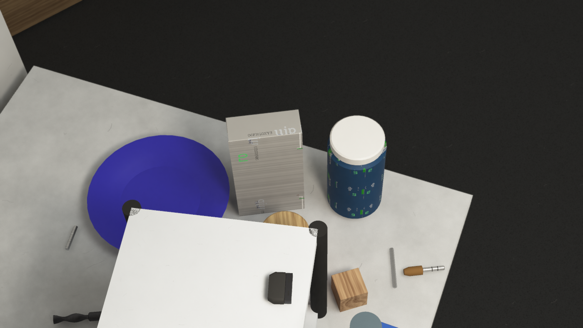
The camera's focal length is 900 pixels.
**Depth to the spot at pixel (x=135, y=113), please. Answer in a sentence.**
It's roughly 53.7in from the lens.

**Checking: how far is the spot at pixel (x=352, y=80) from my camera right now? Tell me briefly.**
Roughly 88.4in.

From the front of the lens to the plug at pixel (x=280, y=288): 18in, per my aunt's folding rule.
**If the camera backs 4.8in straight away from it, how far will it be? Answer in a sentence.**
Going by the figure you gave, it's 22.8in.

